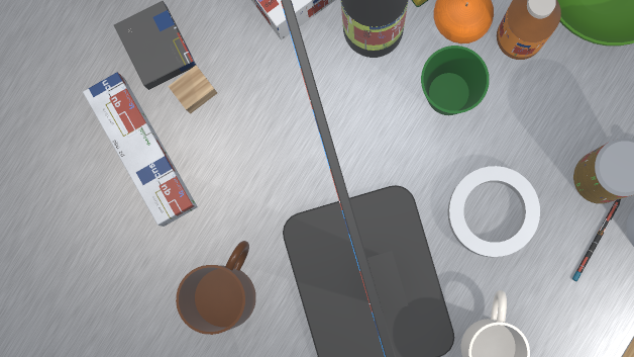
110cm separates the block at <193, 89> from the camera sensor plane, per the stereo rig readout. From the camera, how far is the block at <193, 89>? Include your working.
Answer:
Distance from the camera ≈ 110.0 cm (from the question)
No estimate is needed, so the answer is 110.0 cm.
